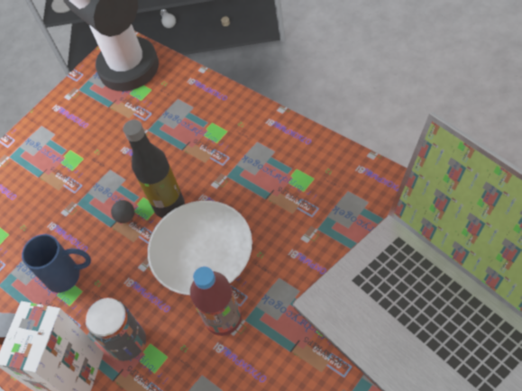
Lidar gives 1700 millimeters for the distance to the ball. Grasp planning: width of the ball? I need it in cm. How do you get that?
Depth = 170.0 cm (from the question)
Opposite edges: (111, 211), (134, 211)
Size in the image = 134 − 111 = 23 px
Focal length ≈ 680 px
Physical size = depth × size in the image / focal length = 170.0 × 23 / 680 = 5.8 cm
